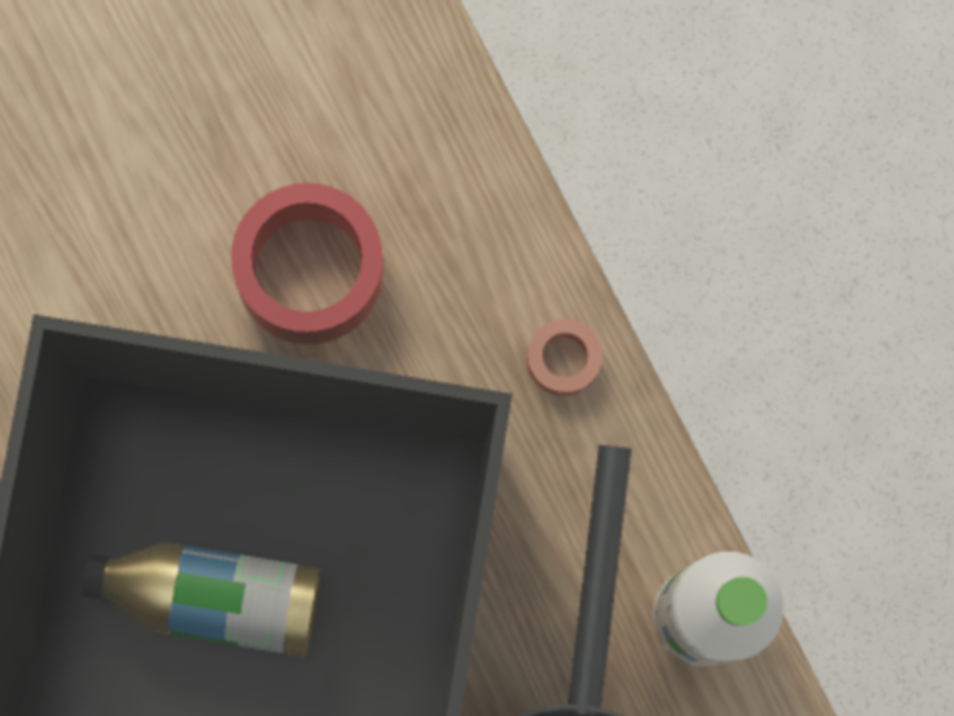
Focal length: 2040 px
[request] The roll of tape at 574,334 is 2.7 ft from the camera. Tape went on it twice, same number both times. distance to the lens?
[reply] 2.7 ft
